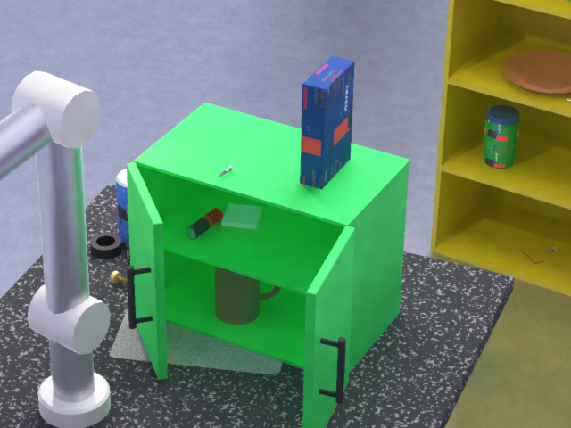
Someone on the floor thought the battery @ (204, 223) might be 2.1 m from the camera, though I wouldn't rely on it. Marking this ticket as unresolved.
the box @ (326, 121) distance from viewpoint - 2.4 m.
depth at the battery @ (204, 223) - 2.6 m.
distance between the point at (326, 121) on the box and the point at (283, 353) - 0.4 m.
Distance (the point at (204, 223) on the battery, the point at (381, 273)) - 0.3 m.
